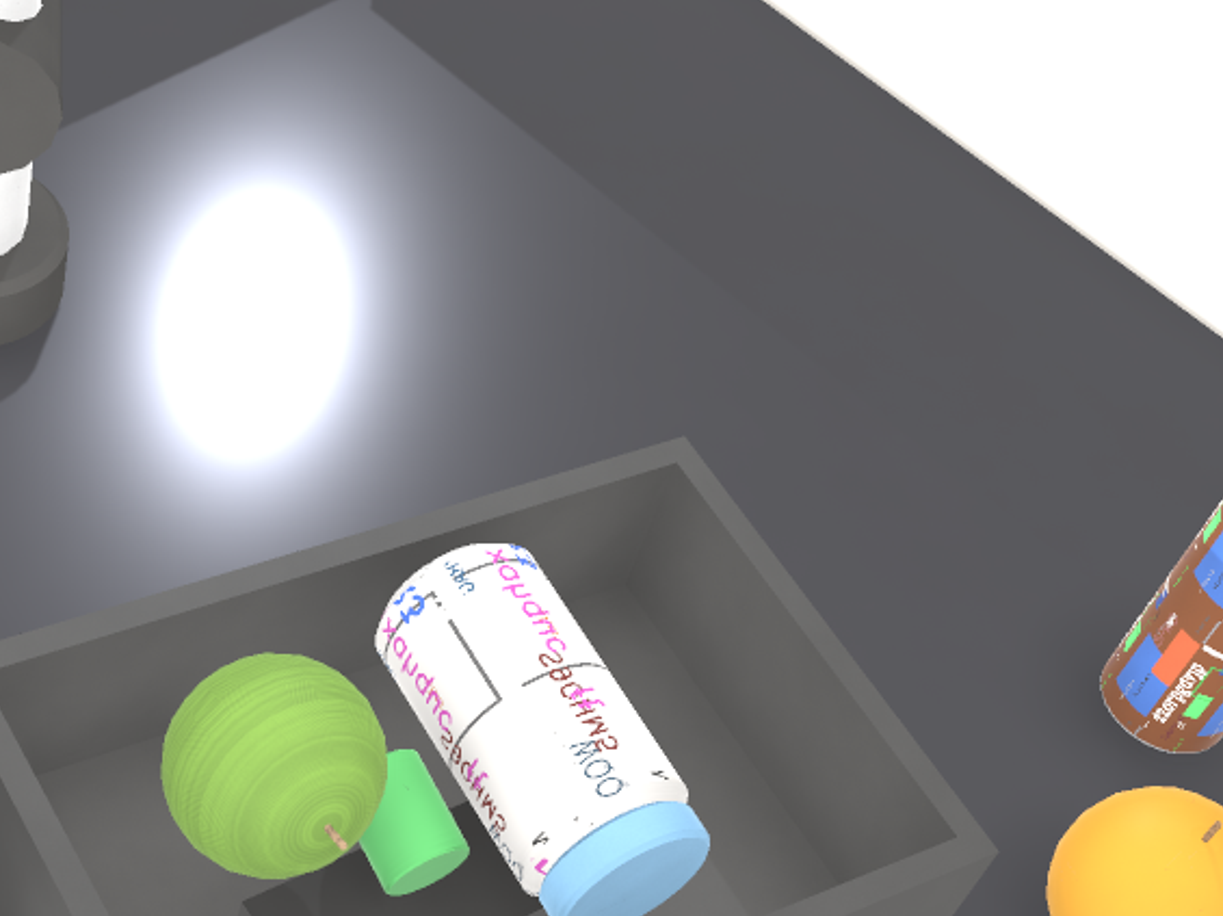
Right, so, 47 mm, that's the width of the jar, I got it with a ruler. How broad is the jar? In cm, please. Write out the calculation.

Real span = 4.7 cm (your figure)
No estimate is needed, so the answer is 4.7 cm.
